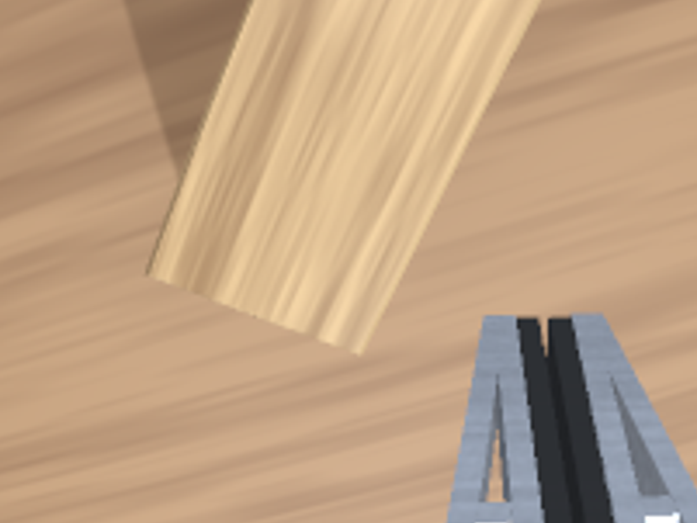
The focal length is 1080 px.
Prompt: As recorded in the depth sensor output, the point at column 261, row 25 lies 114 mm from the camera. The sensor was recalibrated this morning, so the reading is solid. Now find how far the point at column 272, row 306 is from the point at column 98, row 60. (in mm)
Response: around 43 mm

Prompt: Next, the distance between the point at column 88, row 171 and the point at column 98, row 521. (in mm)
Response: around 67 mm

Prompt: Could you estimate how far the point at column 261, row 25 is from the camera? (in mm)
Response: 114 mm

